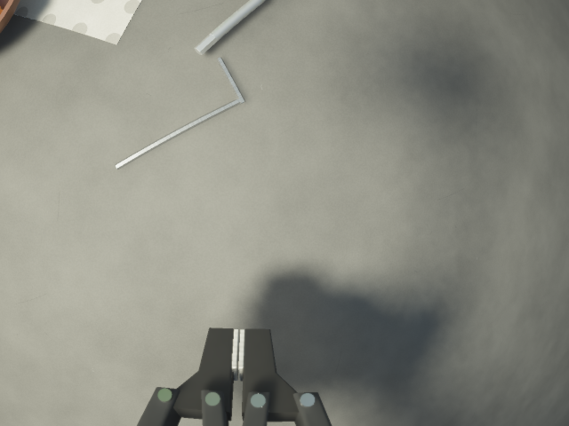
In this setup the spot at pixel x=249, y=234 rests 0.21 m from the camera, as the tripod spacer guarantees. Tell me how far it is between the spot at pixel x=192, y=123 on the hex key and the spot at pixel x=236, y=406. 0.205 m
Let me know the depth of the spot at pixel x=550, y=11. 0.271 m
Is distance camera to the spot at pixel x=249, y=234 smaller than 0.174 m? No
